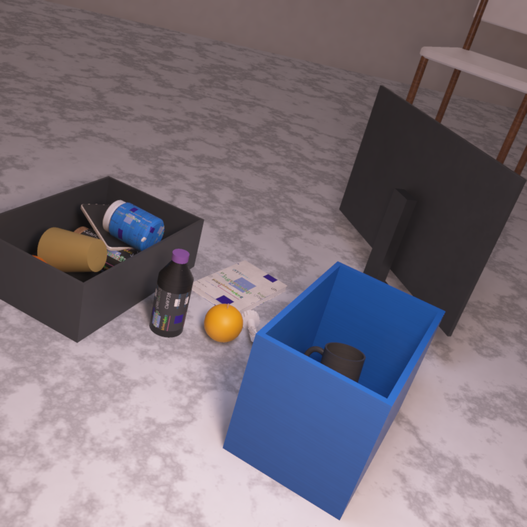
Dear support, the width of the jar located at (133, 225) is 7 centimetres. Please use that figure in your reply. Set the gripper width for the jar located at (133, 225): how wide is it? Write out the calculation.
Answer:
Physical span = 7.0 cm, as given
No estimate is needed, so the answer is 7.0 cm.
